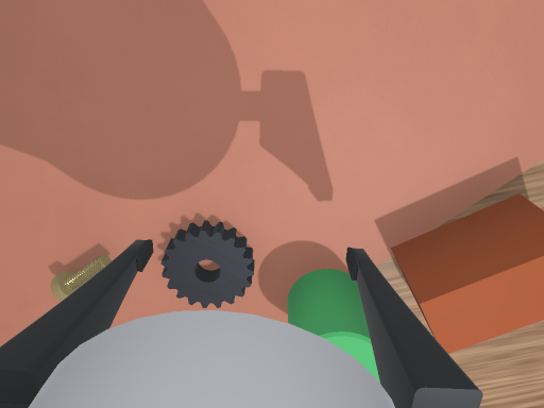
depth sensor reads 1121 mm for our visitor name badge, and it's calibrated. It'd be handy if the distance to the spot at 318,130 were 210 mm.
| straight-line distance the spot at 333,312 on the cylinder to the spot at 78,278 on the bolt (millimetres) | 128 |
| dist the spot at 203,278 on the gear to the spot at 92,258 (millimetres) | 60 |
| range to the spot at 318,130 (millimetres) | 184 |
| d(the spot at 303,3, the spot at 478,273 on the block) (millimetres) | 131 |
